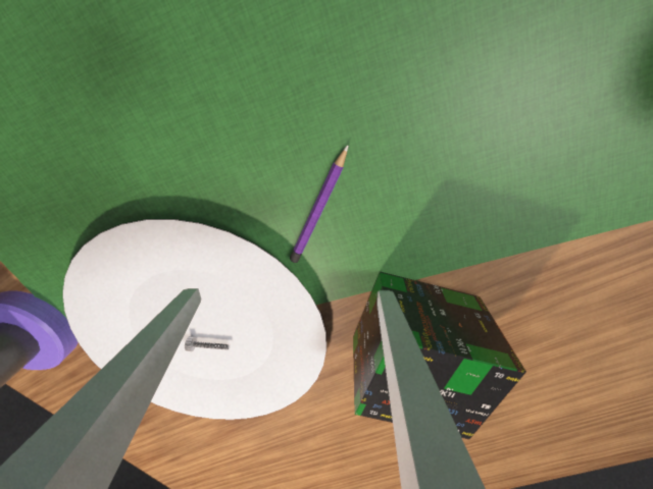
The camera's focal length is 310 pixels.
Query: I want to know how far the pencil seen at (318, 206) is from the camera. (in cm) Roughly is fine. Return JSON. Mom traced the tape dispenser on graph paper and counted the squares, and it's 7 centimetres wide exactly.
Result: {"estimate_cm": 23}
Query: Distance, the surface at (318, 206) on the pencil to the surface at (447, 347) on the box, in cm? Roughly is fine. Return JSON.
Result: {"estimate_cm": 13}
